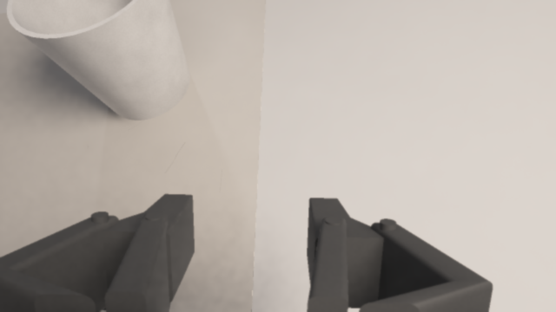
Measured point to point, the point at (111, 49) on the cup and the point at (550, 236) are 256 millimeters apart.
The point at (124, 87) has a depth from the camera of 265 millimeters.
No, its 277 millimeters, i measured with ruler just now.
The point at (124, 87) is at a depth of 277 millimeters.
